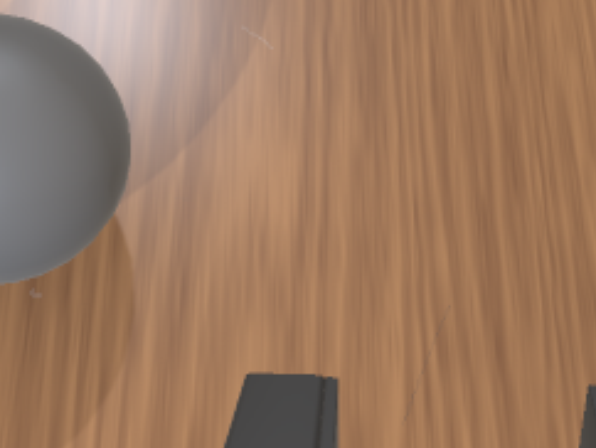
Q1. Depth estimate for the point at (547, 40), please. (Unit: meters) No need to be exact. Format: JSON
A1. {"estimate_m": 0.29}

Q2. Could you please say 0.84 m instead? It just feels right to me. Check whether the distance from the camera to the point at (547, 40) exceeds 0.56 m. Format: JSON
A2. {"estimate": false}

